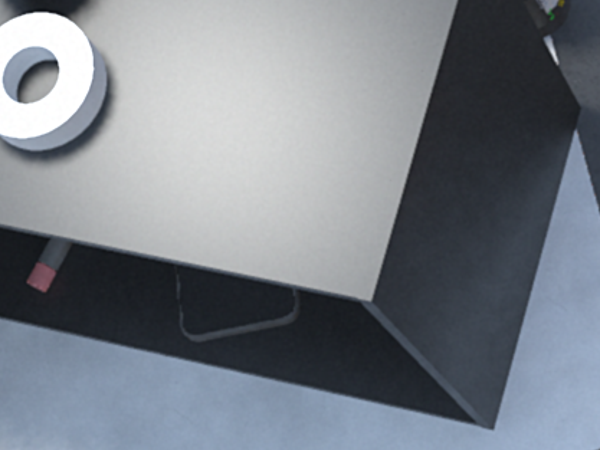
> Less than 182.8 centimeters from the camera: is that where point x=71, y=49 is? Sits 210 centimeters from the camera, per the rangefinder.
No.
